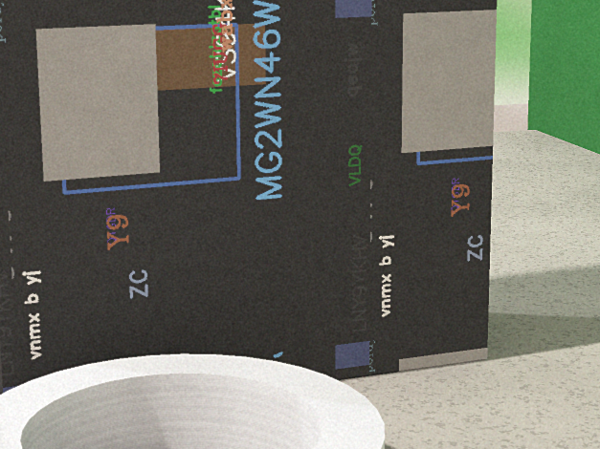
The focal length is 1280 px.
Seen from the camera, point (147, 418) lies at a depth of 364 mm.
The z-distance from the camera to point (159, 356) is 375 mm.
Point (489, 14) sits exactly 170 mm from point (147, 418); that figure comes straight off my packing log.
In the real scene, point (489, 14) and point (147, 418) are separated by 170 mm, point to point.
